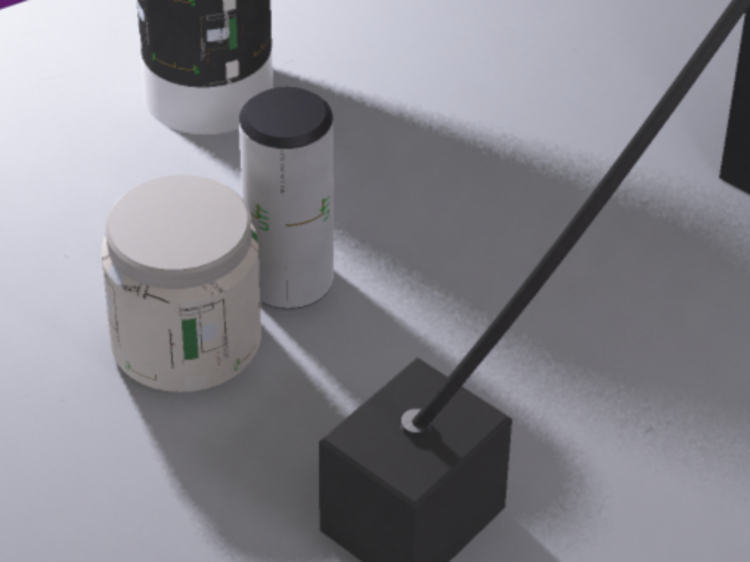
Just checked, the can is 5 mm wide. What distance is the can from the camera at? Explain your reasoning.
5 mm can't be right, so I'll go by the picture.
True size: about 5.1 cm
Edges: (242, 198), (332, 198)
Size in pixels = 332 - 242 = 90 px
Focal length: about 1900 px
Depth = focal length * true size / size in pixels = 1900 * 5.1 / 90 = 107.7 cm
